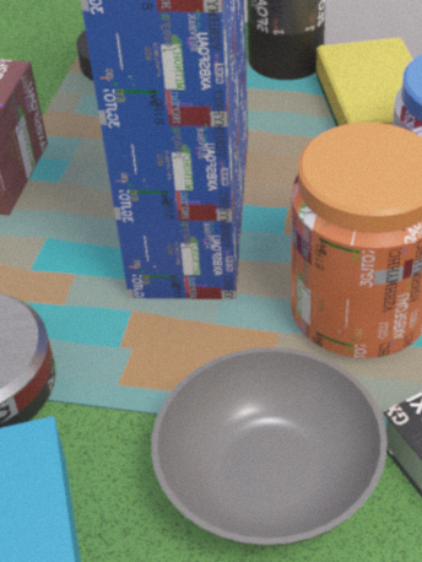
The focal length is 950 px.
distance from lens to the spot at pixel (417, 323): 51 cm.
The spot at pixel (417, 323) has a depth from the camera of 51 cm.
